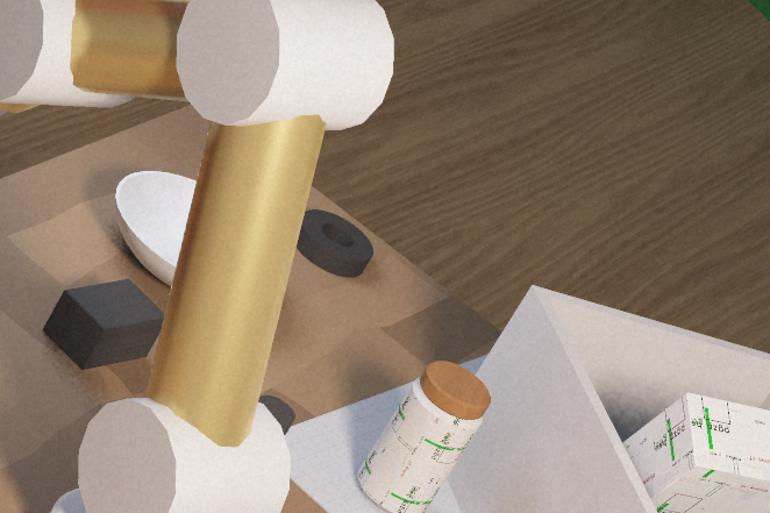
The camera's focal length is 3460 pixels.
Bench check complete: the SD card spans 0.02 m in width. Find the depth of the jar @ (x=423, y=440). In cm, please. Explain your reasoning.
Real size ≈ 5.9 cm
Edge pixels: (391, 418), (456, 460)
Size in pixels = √((456 − 391)² + (460 − 418)²) = 77 px
Depth = focal length × real size / size in pixels = 3460 × 5.9 / 77 = 265.1 cm
